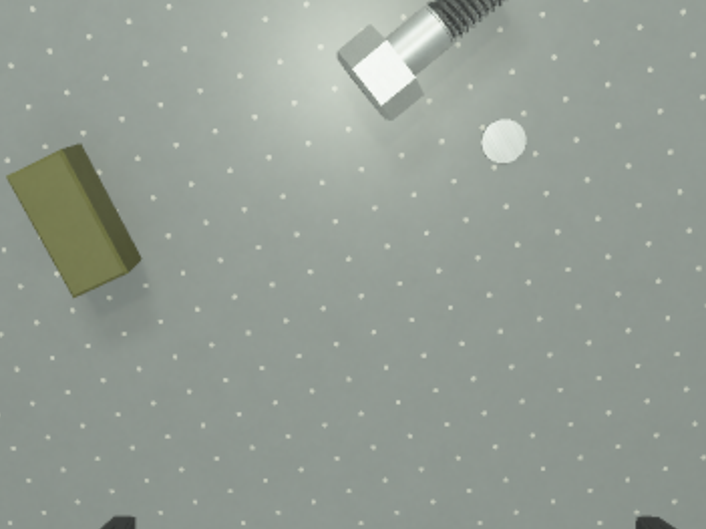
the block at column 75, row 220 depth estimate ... 0.312 m
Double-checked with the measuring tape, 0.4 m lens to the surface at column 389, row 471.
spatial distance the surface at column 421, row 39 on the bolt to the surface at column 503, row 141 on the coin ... 0.066 m
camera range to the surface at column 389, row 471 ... 0.4 m
